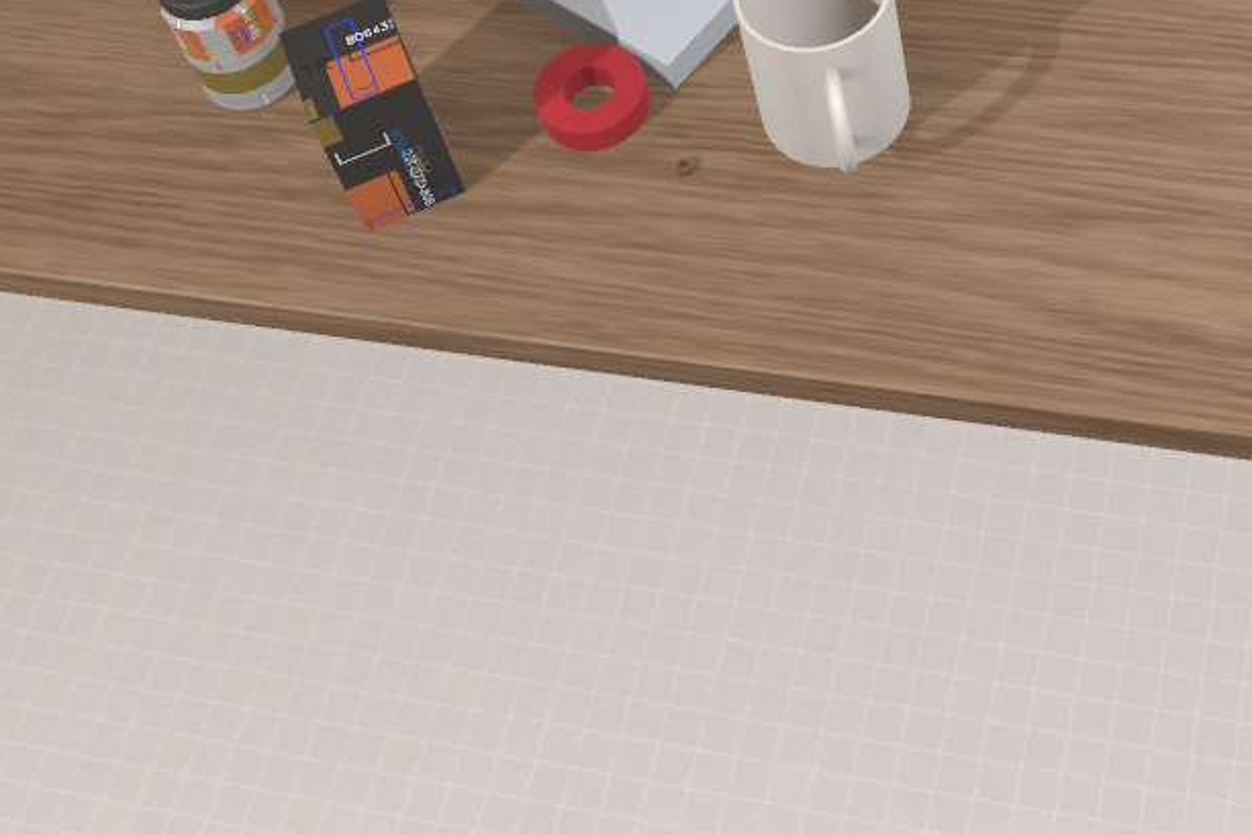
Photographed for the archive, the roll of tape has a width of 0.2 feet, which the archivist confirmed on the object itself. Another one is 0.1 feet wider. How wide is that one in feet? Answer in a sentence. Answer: That would be 0.3 feet.
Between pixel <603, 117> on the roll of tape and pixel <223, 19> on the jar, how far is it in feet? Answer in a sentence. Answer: I get 0.7 feet.
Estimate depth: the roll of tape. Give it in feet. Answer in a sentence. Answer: It's 4.1 feet away.
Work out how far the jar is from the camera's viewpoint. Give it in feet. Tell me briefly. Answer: 4.1 feet.
